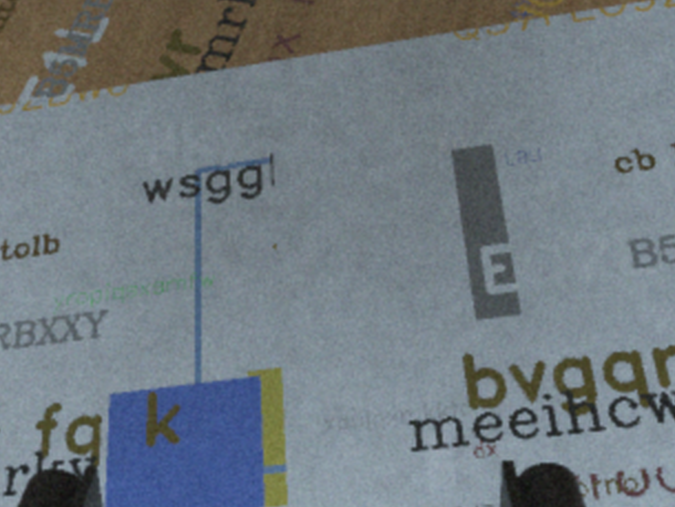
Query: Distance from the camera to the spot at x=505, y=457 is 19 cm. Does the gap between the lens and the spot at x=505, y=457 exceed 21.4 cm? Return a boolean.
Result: false
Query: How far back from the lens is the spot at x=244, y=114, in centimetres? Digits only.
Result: 23.1
